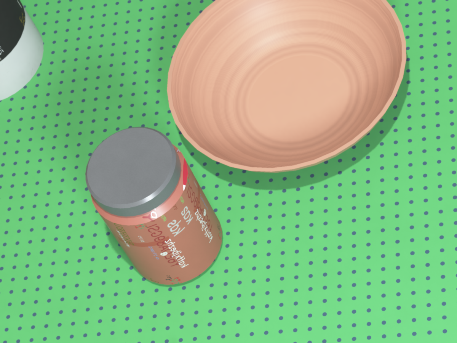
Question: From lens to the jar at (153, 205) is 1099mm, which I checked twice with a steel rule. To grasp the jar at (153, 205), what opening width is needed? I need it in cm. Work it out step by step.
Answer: Depth = 109.9 cm, as given
Edges: (110, 230), (197, 181)
Apparent size = sqrt((197 - 110)^2 + (230 - 181)^2) = 100 px
Focal length: about 1610 px
Real size = depth * apparent size / focal length = 109.9 * 100 / 1610 = 6.8 cm
